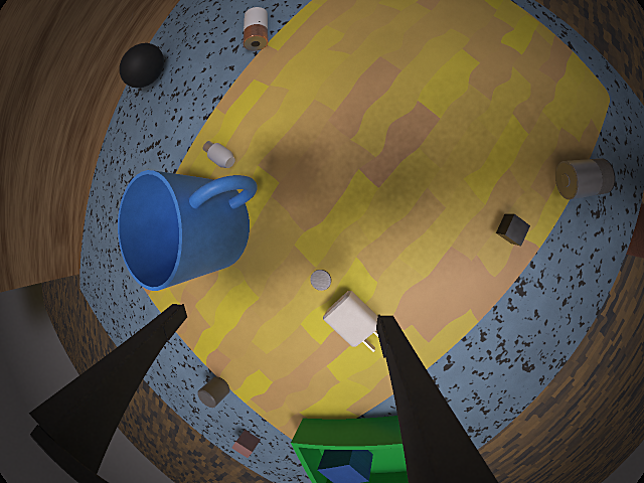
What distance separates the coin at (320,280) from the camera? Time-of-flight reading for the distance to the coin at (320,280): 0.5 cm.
It looks closer to 20.8 cm, so I'd double-check that 0.5 cm.

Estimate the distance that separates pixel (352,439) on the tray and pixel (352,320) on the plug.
13.3 cm

